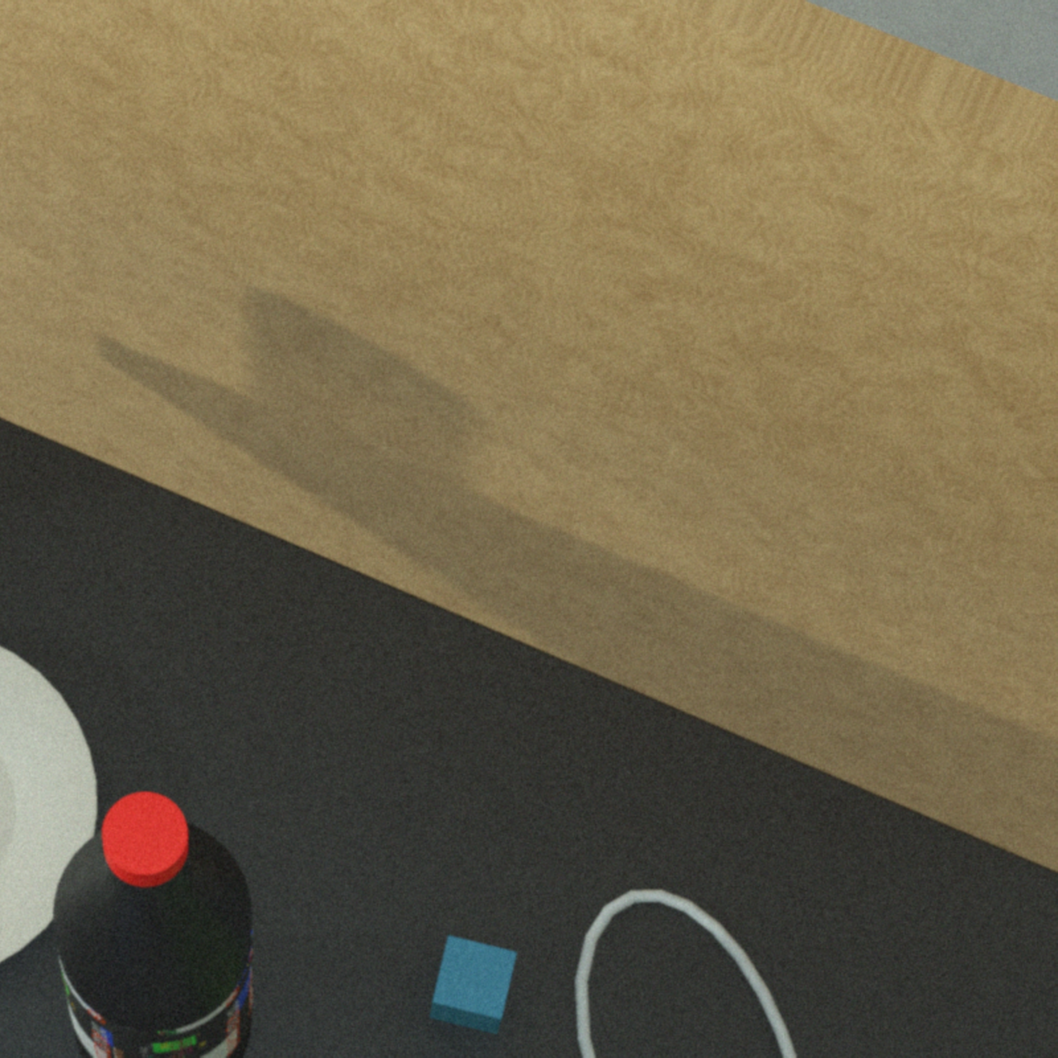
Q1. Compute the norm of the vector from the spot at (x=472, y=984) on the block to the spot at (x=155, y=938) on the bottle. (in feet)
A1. 0.8 ft

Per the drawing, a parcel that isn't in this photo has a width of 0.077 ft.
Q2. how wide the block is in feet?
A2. 0.1 ft

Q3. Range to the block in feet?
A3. 5.3 ft

